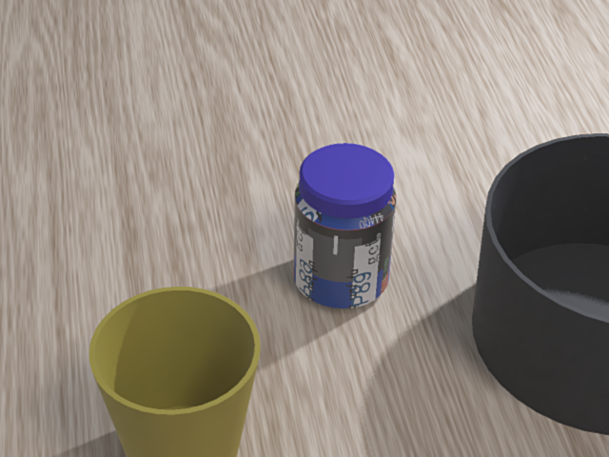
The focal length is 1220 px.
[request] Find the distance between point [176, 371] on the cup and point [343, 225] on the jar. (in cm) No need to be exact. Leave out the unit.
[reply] 13
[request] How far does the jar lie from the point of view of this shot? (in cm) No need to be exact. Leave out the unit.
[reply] 74
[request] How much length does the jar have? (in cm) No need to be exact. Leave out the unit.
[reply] 11
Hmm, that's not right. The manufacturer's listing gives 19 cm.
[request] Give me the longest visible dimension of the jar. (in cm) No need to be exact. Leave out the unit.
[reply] 19
